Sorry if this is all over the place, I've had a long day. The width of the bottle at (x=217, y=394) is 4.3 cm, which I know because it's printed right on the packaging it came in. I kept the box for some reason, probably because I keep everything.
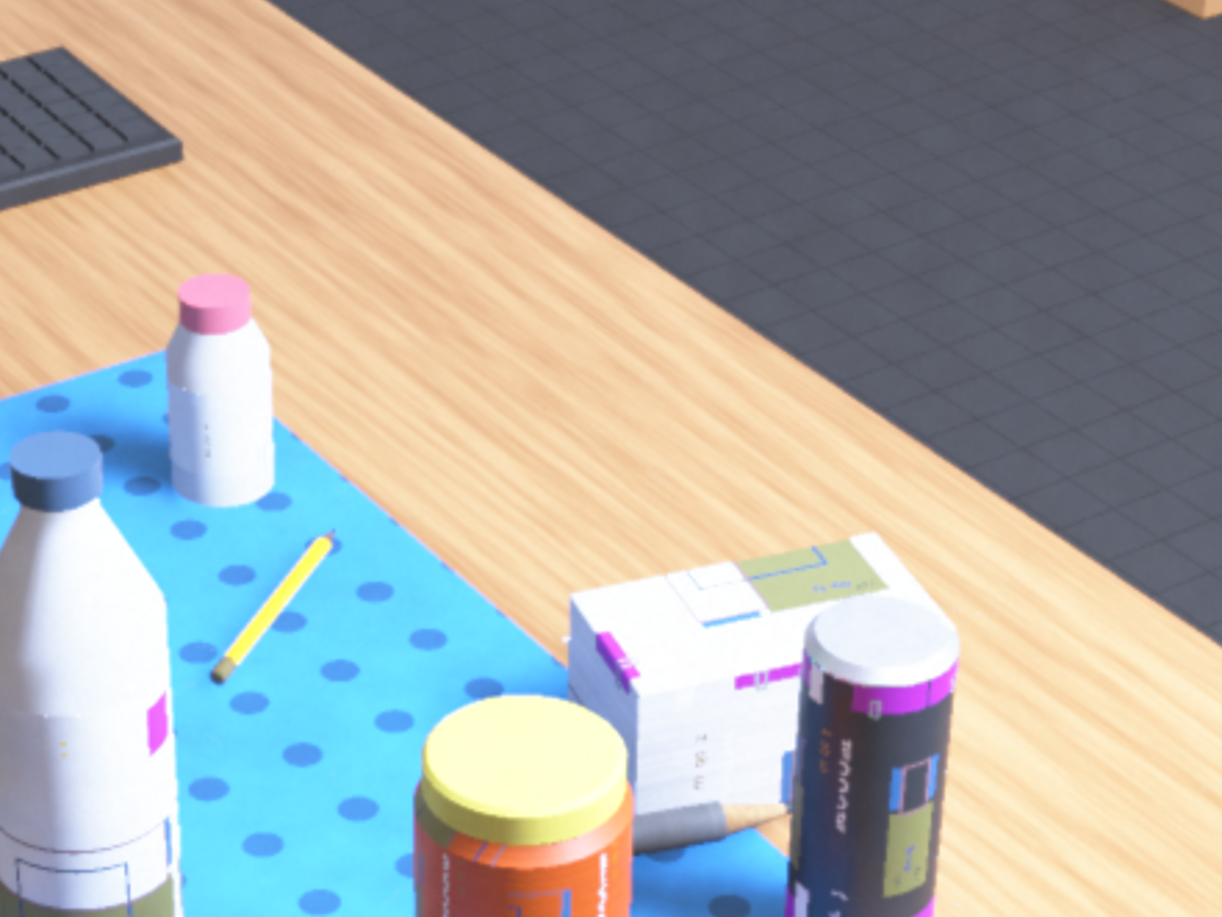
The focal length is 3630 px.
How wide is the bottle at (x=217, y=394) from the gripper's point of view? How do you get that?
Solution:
Real span = 4.3 cm (your figure)
So the width is 4.3 cm.
